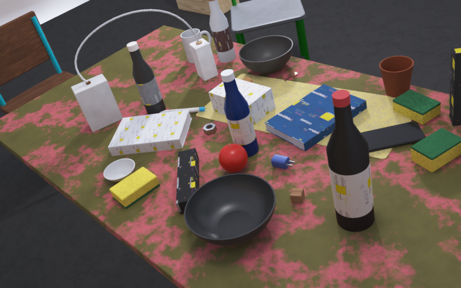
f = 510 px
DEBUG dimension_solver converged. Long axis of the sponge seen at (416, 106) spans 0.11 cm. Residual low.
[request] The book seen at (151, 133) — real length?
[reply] About 0.22m, I think.
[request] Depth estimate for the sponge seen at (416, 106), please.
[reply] It's about 1.23m away.
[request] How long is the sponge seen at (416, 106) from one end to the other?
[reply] 0.11 cm can't be right. It looks like about 0.11m.
